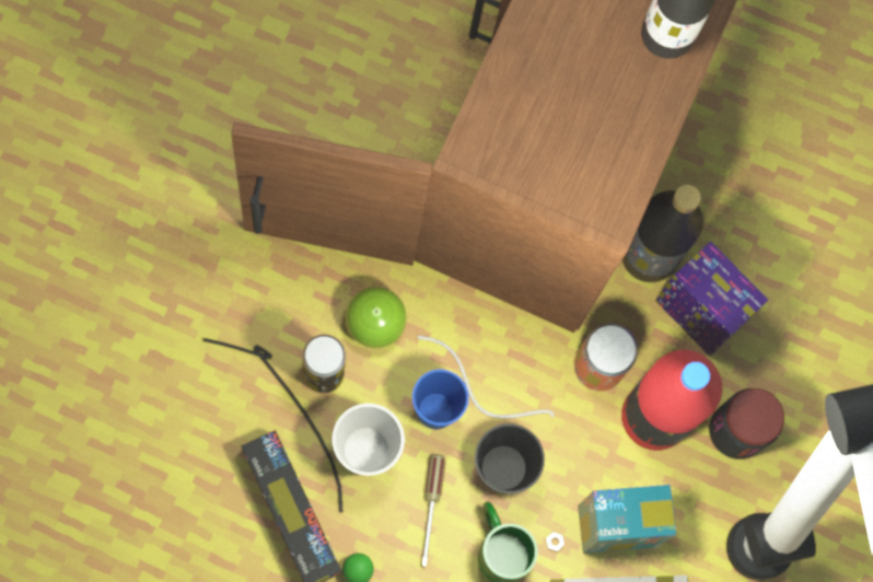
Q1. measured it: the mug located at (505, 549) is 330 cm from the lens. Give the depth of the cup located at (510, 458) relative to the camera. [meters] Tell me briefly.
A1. Depth: 3.34 metres.

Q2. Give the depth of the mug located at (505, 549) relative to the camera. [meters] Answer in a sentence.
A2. The depth is 3.3 metres.

